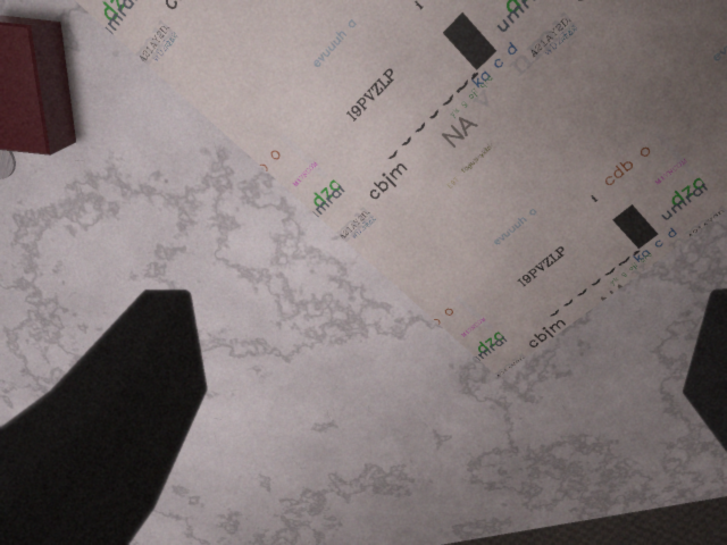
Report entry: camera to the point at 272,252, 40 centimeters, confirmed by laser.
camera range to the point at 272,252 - 40 centimeters
